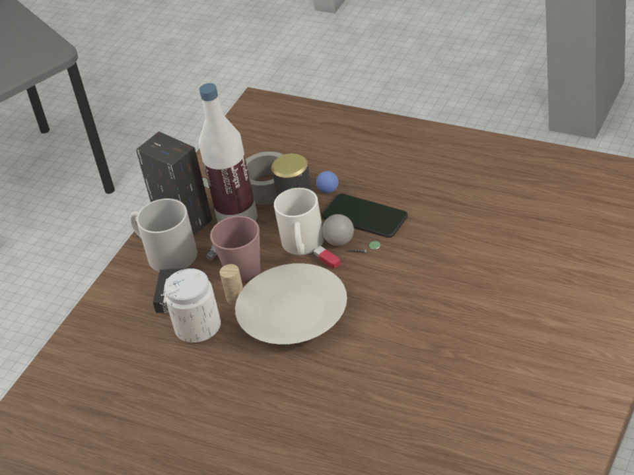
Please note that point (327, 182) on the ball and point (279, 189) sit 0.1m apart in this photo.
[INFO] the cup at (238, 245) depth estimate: 2.2m
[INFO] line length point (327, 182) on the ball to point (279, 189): 0.1m
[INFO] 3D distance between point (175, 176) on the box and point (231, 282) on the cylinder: 0.2m
